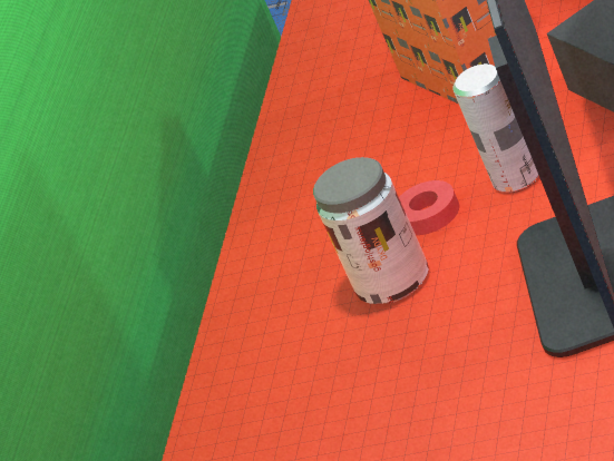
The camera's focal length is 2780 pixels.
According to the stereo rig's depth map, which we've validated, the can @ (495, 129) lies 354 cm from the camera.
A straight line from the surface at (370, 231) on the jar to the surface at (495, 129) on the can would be 23 cm long.
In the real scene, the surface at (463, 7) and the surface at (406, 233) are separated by 39 cm, point to point.
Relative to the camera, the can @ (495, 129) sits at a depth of 354 cm.
